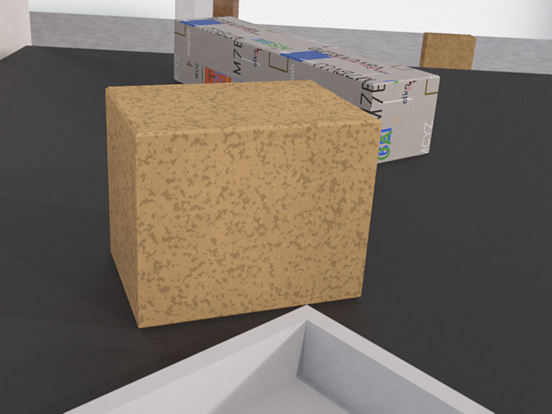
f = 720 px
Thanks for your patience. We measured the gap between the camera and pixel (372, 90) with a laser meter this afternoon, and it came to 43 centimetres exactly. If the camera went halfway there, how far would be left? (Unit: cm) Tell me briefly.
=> It works out to 21.5 centimetres.
